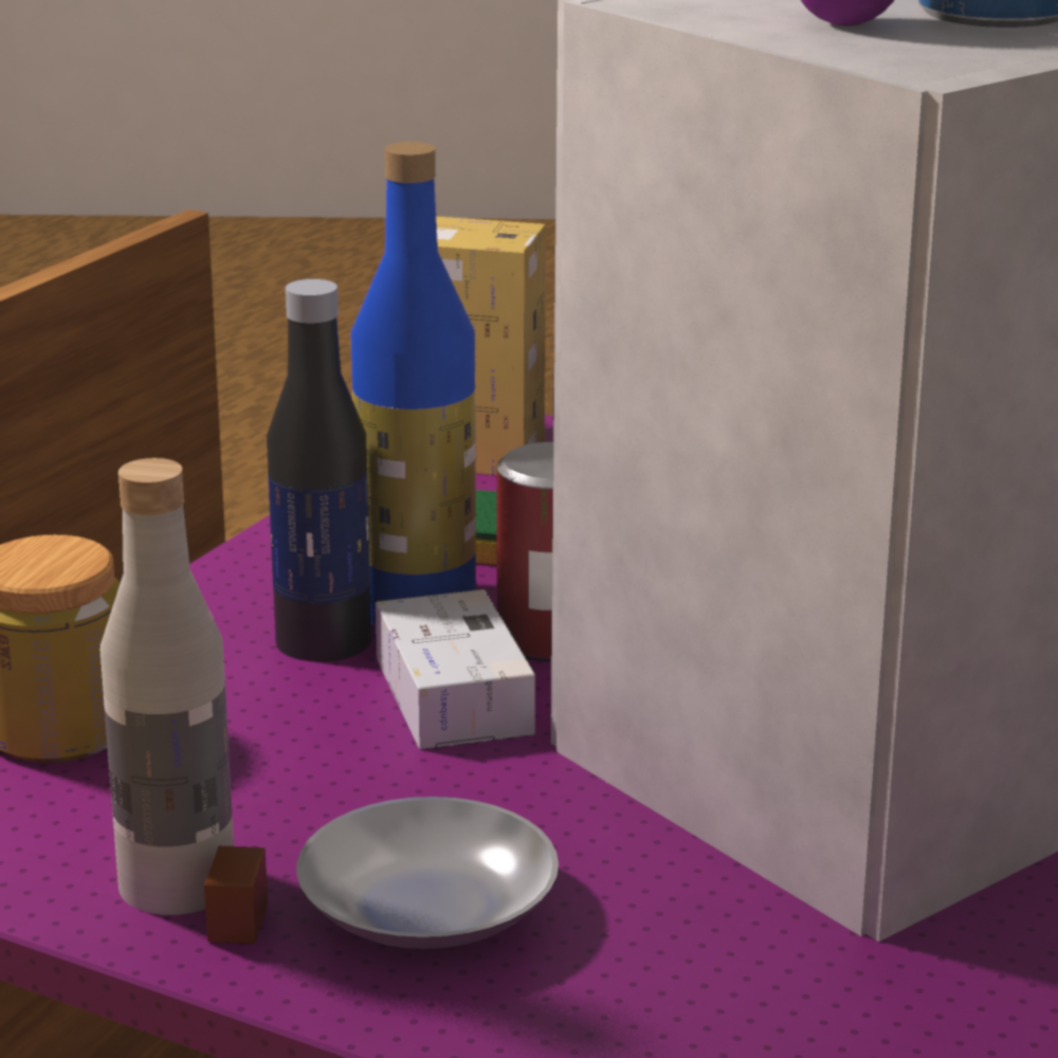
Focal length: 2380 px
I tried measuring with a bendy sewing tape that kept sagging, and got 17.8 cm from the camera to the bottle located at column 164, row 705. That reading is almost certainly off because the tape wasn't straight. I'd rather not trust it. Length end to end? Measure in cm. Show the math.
Distance from the camera ≈ 117.3 cm
Edge pixels: (150, 458), (177, 913)
Size in pixels = √((177 - 150)² + (913 - 458)²) = 456 px
Actual size = distance from the camera · size in pixels / focal length = 117.3 · 456 / 2380 = 22.5 cm
